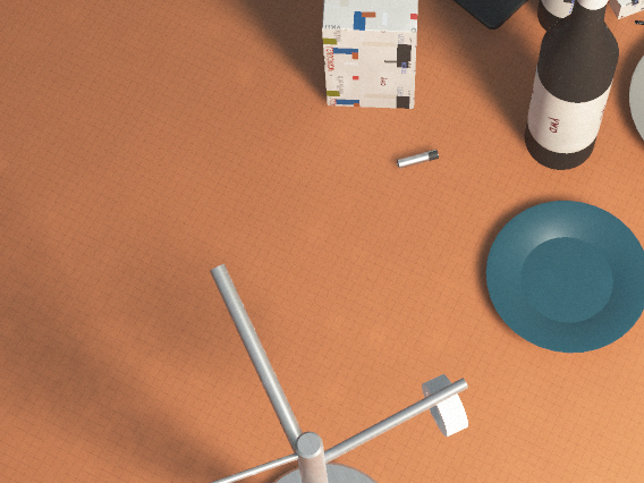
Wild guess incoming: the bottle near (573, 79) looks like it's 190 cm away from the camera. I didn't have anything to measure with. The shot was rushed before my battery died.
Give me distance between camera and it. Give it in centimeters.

146

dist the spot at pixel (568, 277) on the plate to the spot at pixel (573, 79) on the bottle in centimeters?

23

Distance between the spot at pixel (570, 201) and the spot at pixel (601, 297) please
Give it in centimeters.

11

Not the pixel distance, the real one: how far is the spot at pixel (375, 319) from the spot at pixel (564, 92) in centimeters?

30

